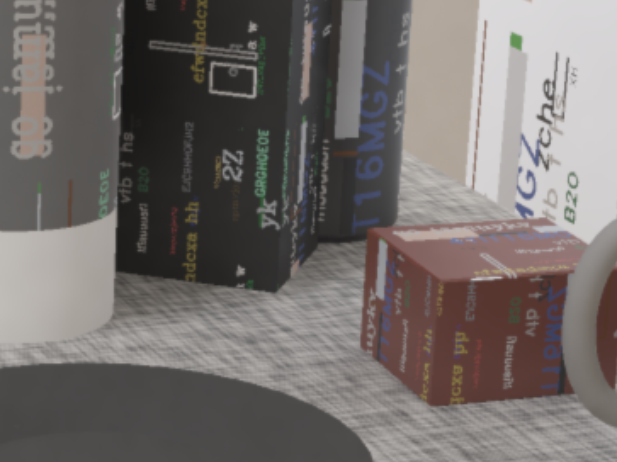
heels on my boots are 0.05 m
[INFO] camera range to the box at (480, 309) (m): 0.84
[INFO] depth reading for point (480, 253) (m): 0.86
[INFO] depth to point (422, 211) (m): 1.07
